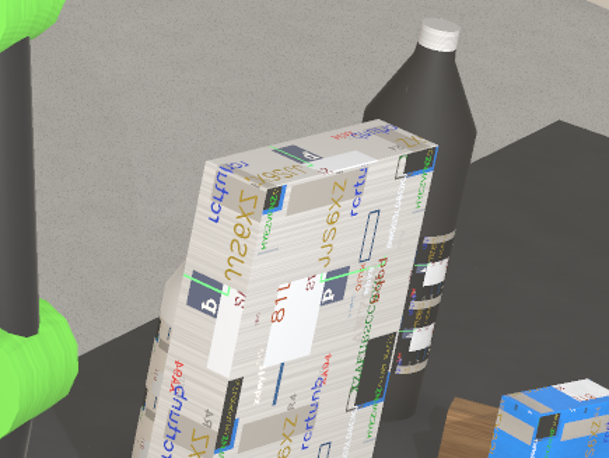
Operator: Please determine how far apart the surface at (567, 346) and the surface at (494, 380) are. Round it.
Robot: approximately 12 cm
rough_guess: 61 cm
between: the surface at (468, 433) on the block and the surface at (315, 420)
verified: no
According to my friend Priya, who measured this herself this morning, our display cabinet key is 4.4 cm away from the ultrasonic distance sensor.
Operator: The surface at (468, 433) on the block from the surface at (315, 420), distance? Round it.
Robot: approximately 26 cm
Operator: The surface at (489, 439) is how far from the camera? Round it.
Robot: approximately 402 cm
